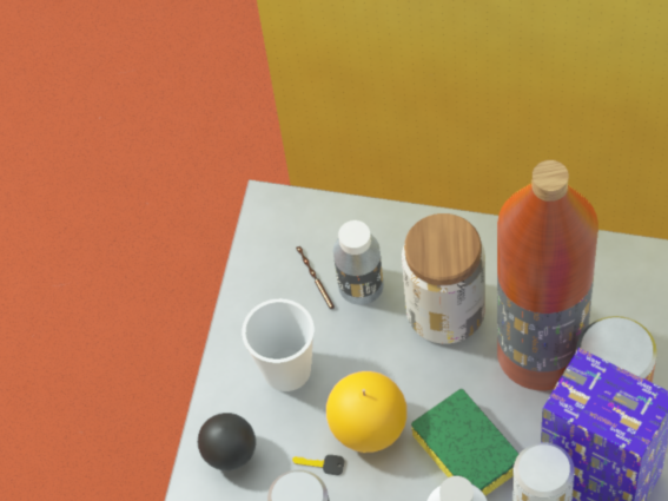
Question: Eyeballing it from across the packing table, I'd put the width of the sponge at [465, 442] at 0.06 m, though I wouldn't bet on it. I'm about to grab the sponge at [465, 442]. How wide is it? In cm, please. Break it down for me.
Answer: Depth ≈ 174.1 cm
Edge pixels: (441, 467), (491, 423)
Size in pixels = √((491 − 441)² + (467 − 423)²) = 67 px
Focal length ≈ 1840 px
Physical size = depth × size in pixels / focal length = 174.1 × 67 / 1840 = 6.3 cm
